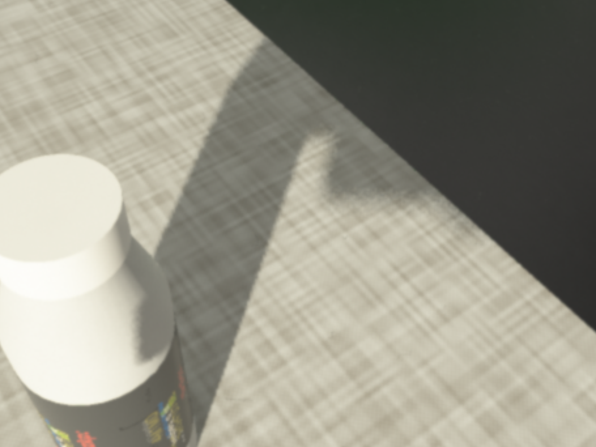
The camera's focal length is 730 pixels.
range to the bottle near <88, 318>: 16.2 cm.
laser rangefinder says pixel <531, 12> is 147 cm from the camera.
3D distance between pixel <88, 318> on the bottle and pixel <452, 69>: 127.6 cm.
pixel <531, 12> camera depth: 147 cm.
